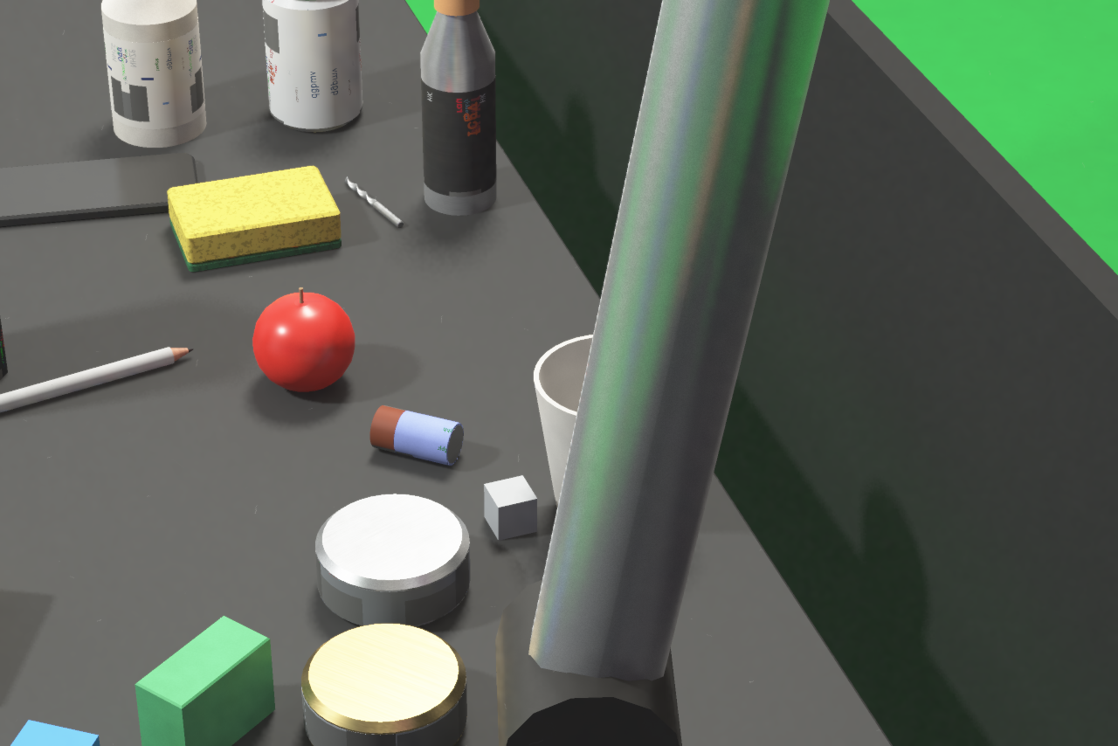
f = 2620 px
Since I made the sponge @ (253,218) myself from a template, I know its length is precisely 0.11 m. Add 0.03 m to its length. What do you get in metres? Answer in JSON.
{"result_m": 0.14}
